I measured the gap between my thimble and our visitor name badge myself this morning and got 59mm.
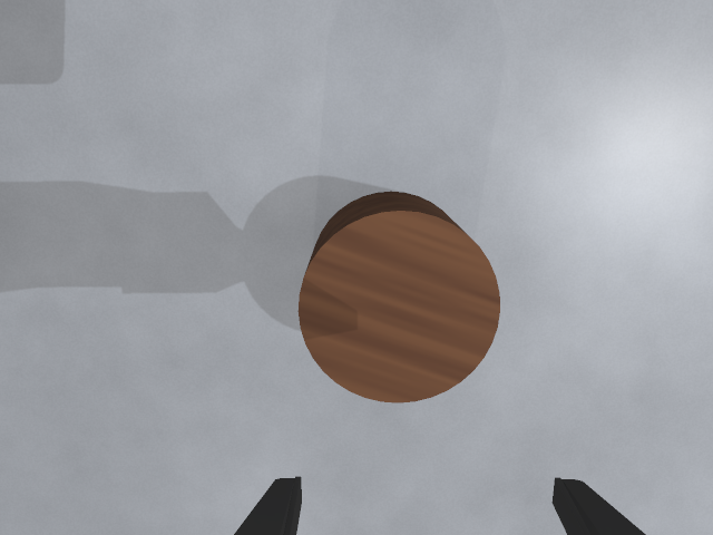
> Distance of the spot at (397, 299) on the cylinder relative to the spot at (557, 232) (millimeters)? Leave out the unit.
76
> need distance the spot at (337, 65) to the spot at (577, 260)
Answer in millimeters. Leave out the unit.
108
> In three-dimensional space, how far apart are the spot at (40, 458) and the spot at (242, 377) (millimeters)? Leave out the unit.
88
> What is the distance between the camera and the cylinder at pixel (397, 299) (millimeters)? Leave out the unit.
155
